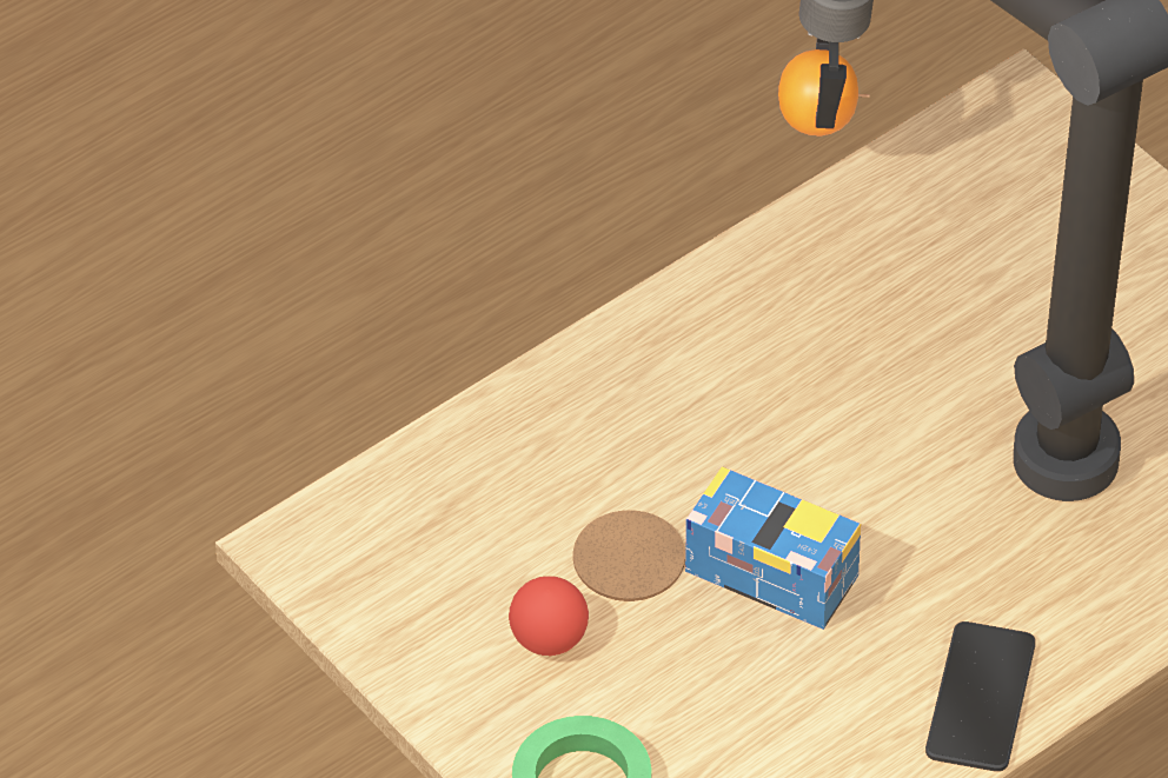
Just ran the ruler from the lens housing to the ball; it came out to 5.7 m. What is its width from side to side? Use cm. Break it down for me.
Distance from the camera = 570.0 cm (your figure)
Edge pixels: (509, 615), (588, 615)
Apparent span = 588 - 509 = 79 px
Focal length ≈ 5280 px
Physical span = distance from the camera × apparent span / focal length = 570.0 × 79 / 5280 = 8.5 cm
